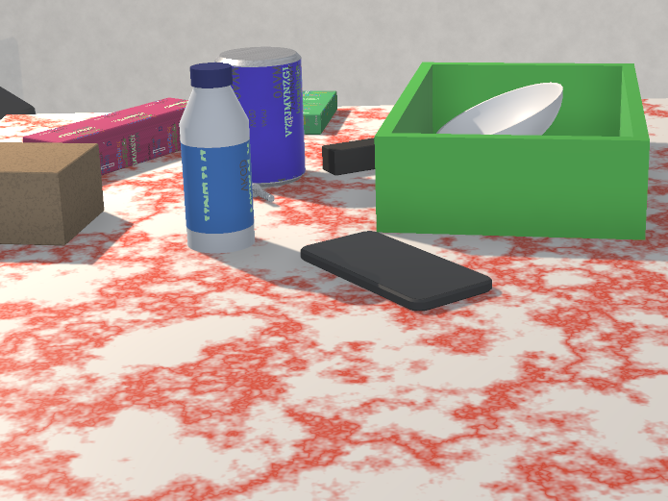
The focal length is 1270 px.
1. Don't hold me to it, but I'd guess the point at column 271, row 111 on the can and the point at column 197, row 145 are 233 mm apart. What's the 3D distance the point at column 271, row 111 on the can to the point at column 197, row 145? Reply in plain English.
Going straight from the point at column 271, row 111 on the can to the point at column 197, row 145 covers 175 mm.
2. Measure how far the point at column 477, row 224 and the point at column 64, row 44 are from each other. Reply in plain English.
From the point at column 477, row 224 to the point at column 64, row 44 it is 3914 mm.
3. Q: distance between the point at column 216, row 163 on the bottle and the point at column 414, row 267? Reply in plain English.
In the real scene, the point at column 216, row 163 on the bottle and the point at column 414, row 267 are separated by 164 mm, point to point.
